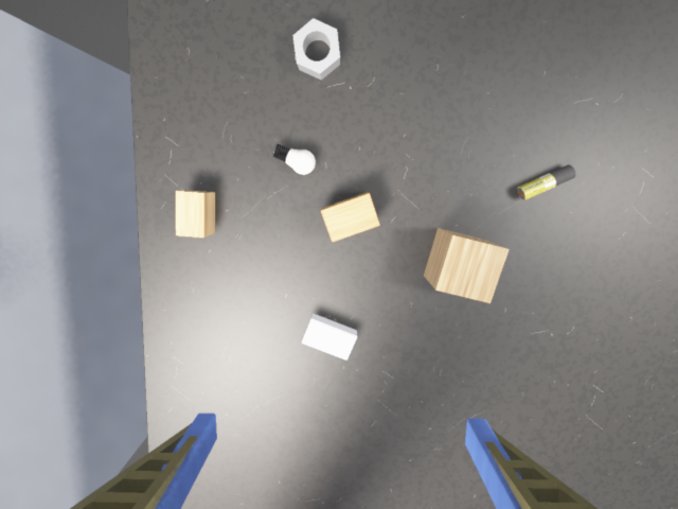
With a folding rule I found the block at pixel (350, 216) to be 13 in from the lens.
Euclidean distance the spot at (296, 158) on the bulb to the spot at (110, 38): 44.1 in
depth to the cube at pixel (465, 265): 12.7 in
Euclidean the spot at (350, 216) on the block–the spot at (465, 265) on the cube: 4.5 in
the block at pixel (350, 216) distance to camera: 13 in
